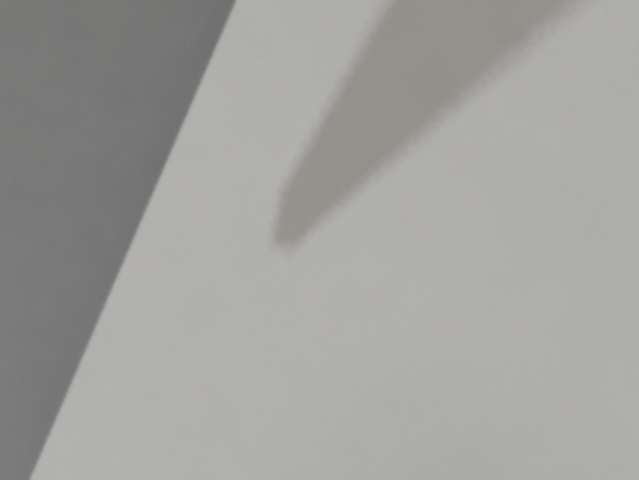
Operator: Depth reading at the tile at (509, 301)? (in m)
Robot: About 0.17 m.
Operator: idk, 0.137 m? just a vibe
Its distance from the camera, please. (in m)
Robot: About 0.17 m.
